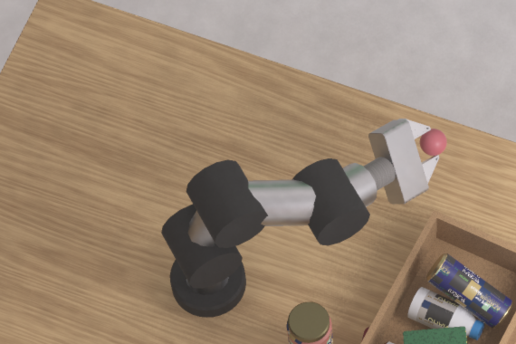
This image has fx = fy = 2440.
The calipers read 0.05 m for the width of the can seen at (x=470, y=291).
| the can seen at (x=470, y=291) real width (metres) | 0.05 |
